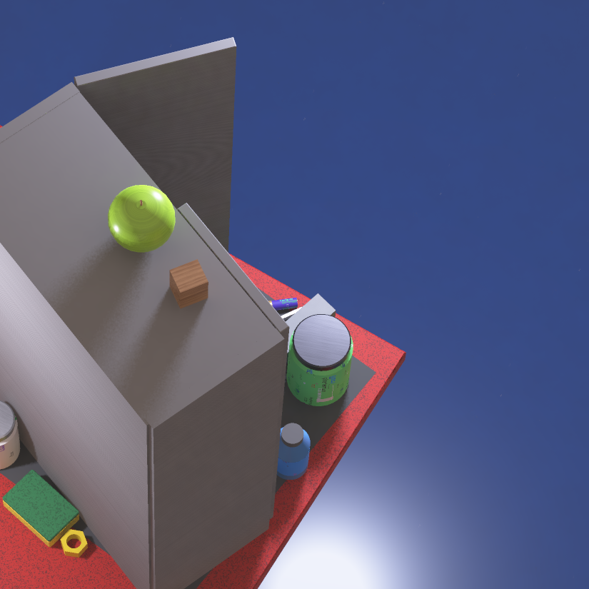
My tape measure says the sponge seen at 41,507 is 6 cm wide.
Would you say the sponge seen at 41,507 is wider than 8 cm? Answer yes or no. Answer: No
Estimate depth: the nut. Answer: 404 cm
